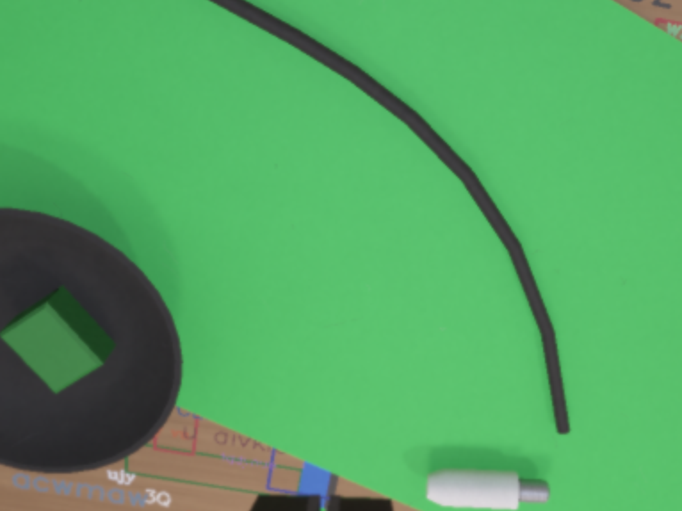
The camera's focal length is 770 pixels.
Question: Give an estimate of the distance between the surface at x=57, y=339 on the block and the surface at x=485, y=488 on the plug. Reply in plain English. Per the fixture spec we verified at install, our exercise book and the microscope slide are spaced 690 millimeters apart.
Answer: The segment joining the surface at x=57, y=339 on the block and the surface at x=485, y=488 on the plug has a length of 180 millimeters.

